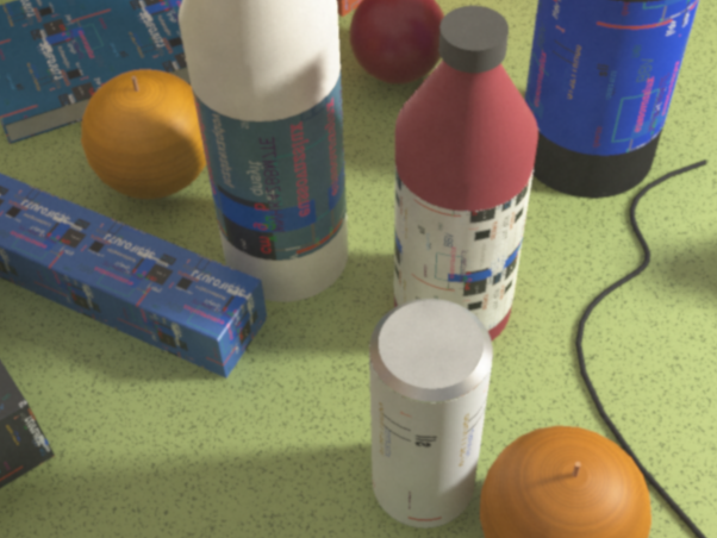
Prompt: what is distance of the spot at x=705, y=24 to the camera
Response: 787 mm.

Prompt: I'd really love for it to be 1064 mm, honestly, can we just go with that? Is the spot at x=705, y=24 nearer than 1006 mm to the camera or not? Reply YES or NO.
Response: YES.

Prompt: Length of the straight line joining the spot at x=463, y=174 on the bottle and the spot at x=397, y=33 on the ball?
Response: 230 mm.

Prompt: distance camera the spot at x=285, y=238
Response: 598 mm.

